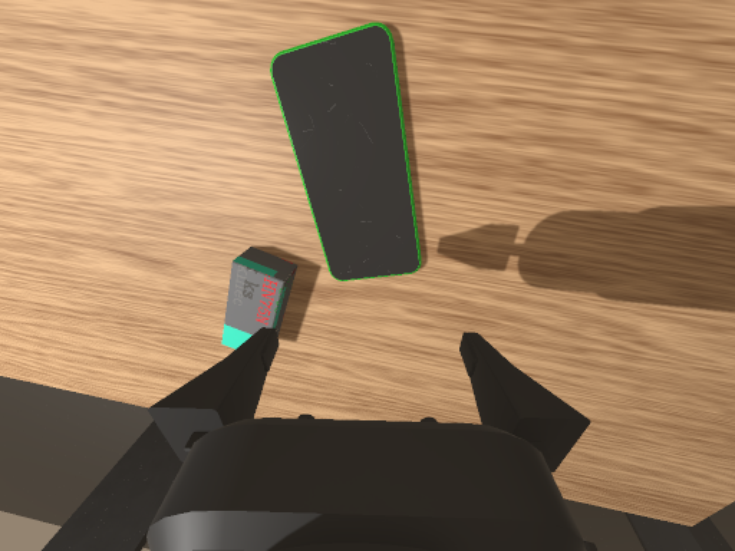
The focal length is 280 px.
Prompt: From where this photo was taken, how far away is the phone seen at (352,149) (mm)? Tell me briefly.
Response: Close to 187 mm.

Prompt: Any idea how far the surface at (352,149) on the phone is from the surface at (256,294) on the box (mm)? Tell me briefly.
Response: ~136 mm

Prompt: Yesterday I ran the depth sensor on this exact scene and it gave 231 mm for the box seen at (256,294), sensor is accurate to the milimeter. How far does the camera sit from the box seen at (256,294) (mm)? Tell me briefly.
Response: It's 231 mm, as stated.

